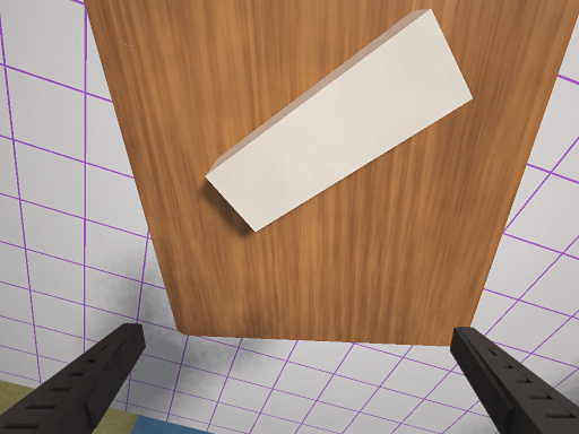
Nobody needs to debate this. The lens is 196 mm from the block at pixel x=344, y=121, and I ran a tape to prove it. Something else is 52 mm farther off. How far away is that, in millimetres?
248 mm

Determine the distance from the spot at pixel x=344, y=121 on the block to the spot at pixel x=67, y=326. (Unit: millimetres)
roughly 369 mm

